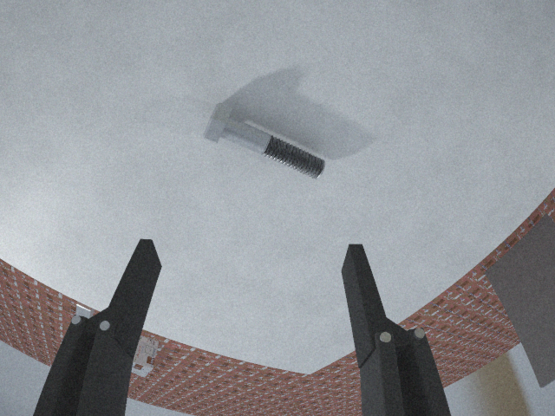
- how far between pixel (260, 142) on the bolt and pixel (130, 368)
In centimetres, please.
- They're about 18.8 cm apart.
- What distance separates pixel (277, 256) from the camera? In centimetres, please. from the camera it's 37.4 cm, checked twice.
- 37.4 cm.
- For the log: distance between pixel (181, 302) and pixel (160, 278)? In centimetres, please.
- 6.2 cm
